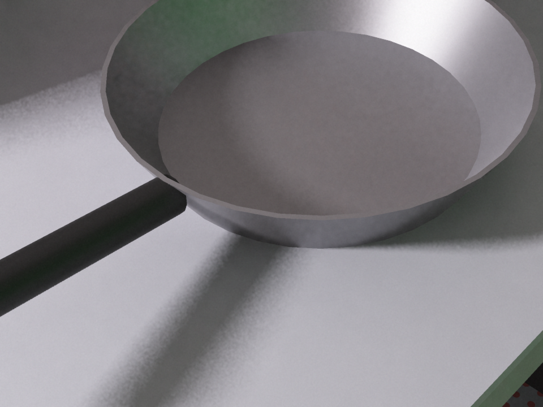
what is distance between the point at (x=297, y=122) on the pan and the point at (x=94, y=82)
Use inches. 5 inches
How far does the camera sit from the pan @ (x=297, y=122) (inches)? 23 inches
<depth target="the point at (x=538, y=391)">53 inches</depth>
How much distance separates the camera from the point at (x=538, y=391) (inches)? 53 inches
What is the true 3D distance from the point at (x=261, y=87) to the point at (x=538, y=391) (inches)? 35 inches
